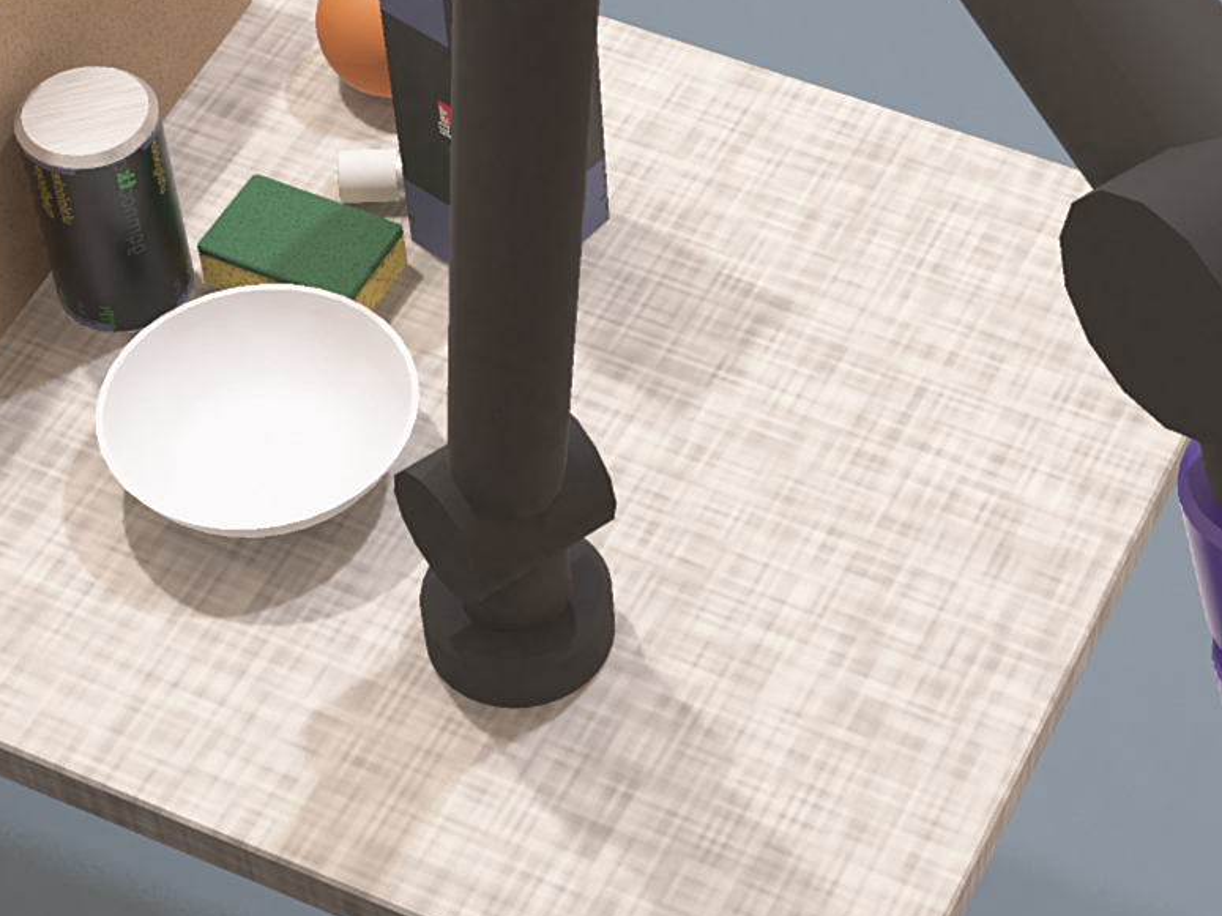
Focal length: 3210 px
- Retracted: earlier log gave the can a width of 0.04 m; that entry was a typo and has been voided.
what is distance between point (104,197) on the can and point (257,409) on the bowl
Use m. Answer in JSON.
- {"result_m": 0.12}
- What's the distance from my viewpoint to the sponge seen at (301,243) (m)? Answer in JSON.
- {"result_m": 1.55}
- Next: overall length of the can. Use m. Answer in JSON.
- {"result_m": 0.13}
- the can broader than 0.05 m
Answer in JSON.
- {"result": true}
